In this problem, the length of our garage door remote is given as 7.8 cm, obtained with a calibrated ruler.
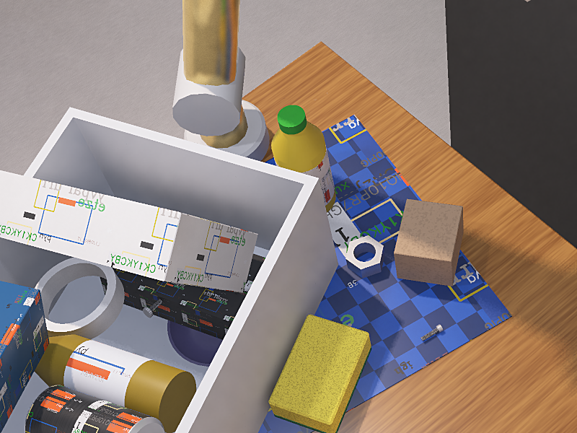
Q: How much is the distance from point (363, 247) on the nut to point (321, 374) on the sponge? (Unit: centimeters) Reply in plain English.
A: roughly 17.2 cm
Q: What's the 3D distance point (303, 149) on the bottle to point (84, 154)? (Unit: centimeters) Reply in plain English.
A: Estimated: 25.1 cm.
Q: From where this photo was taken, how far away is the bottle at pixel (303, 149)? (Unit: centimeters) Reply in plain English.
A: 109.9 cm.
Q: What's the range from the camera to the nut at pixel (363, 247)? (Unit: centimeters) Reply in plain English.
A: 115.2 cm, roughly.
